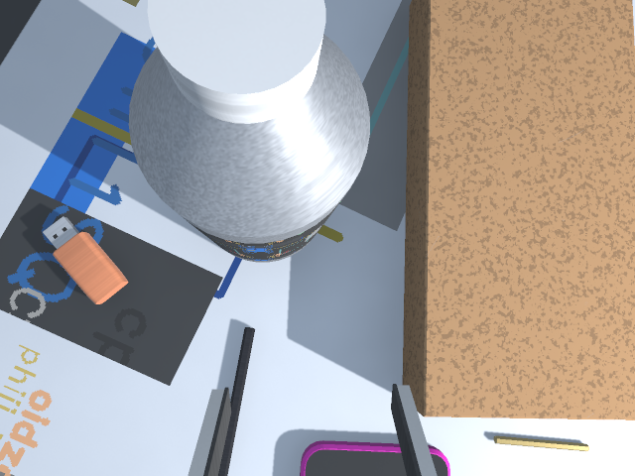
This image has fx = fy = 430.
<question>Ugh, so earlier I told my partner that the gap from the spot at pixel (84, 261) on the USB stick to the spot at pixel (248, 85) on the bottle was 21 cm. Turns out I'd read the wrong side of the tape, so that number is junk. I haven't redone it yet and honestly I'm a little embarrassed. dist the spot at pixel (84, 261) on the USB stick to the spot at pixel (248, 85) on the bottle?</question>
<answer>Approximately 17 cm</answer>
